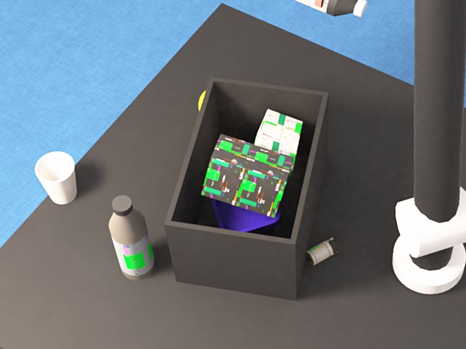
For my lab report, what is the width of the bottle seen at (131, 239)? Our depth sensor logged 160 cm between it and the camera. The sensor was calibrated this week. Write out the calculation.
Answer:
Depth ≈ 160.0 cm, as given
Endpoints: (113, 241), (147, 233)
Apparent span = √((147 − 113)² + (241 − 233)²) = 35 px
Focal length ≈ 1010 px
Physical span = depth × apparent span ÷ focal length = 160.0 × 35 ÷ 1010 = 5.5 cm
